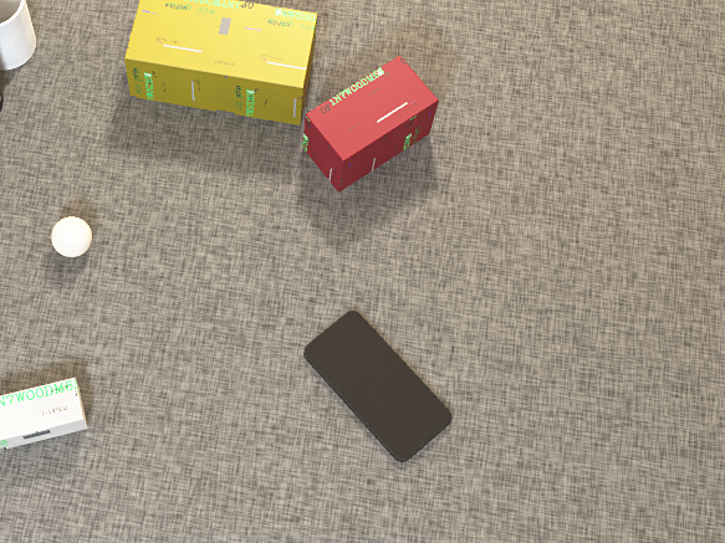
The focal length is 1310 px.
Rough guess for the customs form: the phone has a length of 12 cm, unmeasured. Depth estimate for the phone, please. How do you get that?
Actual span ≈ 15.4 cm
Edge pixels: (327, 328), (428, 441)
Span in pixels = √((428 − 327)² + (441 − 328)²) = 152 px
Depth = focal length × actual span ÷ span in pixels = 1310 × 15.4 ÷ 152 = 132.7 cm
